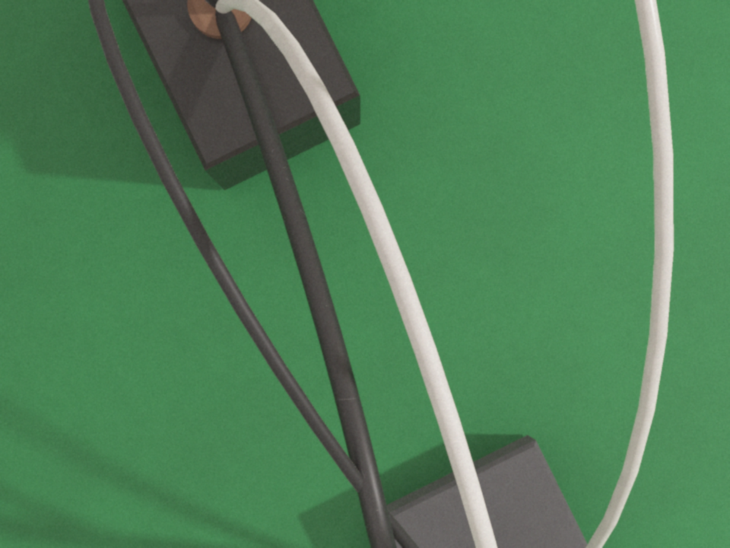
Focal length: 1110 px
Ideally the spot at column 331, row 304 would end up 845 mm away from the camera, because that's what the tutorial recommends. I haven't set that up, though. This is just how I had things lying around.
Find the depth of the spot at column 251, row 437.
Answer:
534 mm.
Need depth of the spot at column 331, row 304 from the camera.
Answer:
398 mm.
